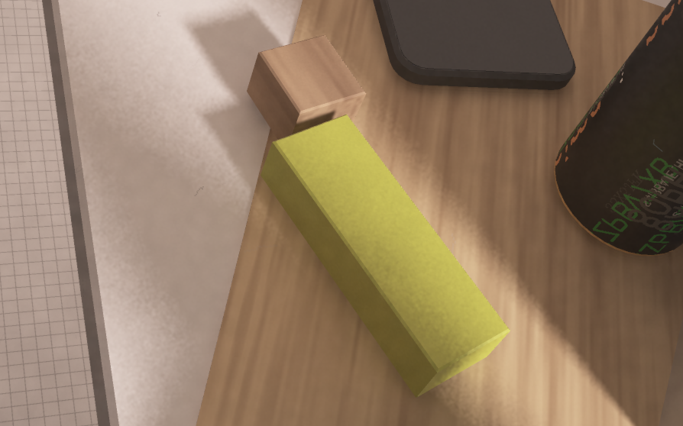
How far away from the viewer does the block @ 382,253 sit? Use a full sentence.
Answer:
The block @ 382,253 has a depth from the camera of 287 mm.
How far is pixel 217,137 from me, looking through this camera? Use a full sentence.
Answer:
Relative to the camera, pixel 217,137 sits at a depth of 319 mm.
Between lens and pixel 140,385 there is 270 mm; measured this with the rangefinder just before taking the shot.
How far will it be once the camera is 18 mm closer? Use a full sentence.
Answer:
That would be 252 mm.
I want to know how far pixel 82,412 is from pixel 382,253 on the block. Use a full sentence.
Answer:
As the crow flies, pixel 382,253 on the block to pixel 82,412 is 700 mm.
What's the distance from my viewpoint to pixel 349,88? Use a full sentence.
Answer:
The distance between the lens and pixel 349,88 is 322 mm.
